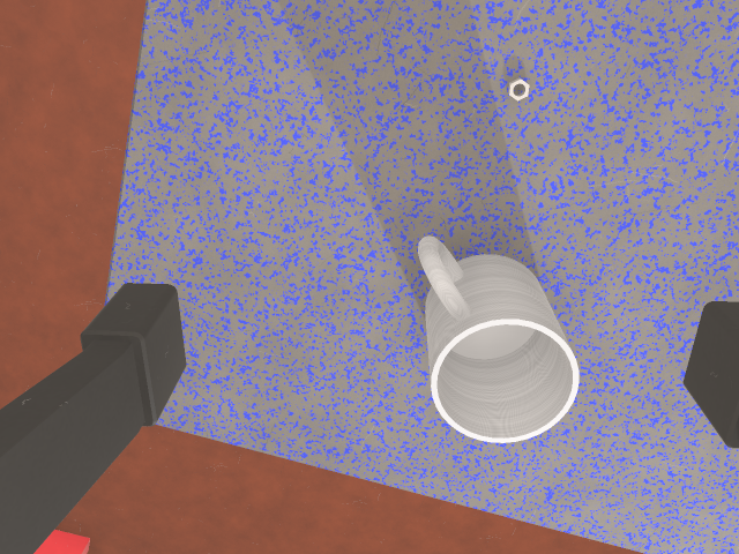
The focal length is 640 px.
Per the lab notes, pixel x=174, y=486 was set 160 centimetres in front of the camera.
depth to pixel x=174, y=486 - 160 centimetres
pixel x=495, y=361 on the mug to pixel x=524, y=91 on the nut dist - 16.6 centimetres
